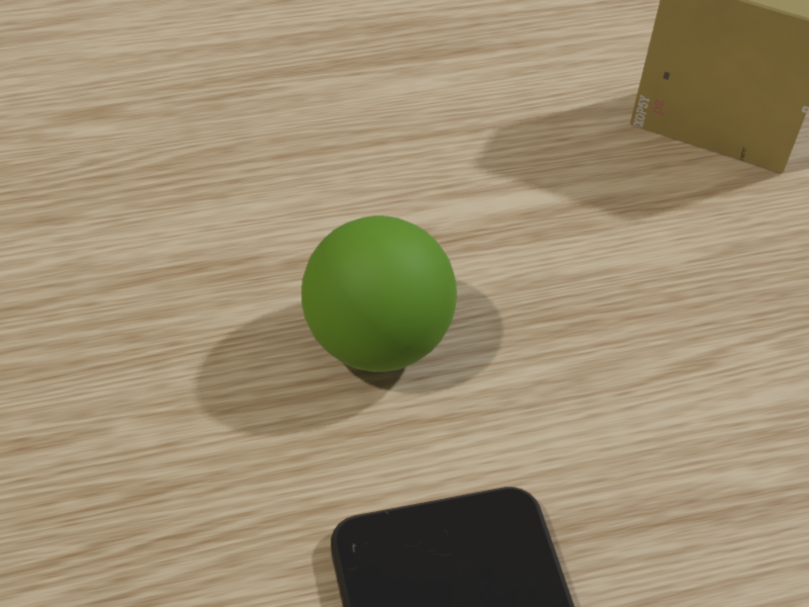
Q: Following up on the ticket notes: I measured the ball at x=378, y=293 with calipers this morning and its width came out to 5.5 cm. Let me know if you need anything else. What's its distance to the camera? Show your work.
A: Actual size = 5.5 cm (given)
Endpoints: (301, 293), (456, 293)
Size in the image = 456 - 301 = 155 px
Focal length ≈ 1230 px
Distance from the camera = focal length · actual size / size in the image = 1230 · 5.5 / 155 = 43.6 cm
